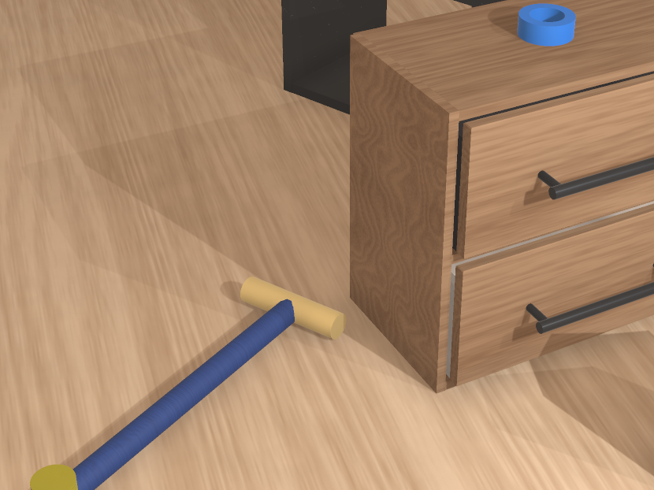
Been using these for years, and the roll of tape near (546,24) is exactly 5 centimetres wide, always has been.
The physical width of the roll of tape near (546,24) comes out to 5 centimetres.
